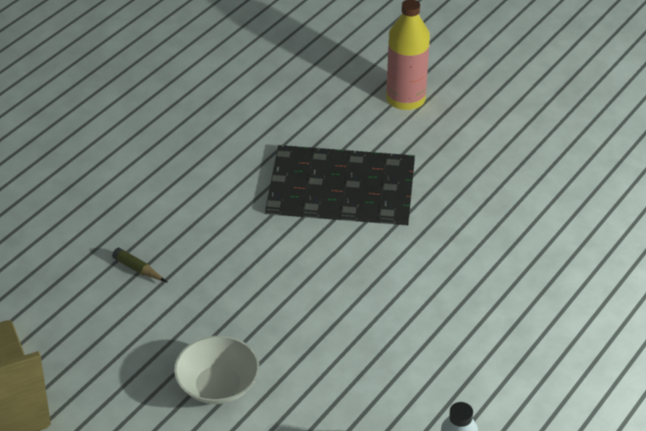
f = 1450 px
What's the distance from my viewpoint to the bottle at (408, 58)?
7.8 feet
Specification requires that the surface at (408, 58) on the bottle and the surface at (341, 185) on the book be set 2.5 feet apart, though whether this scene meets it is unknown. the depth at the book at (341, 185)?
7.6 feet
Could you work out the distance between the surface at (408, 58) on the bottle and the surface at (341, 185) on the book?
0.8 feet
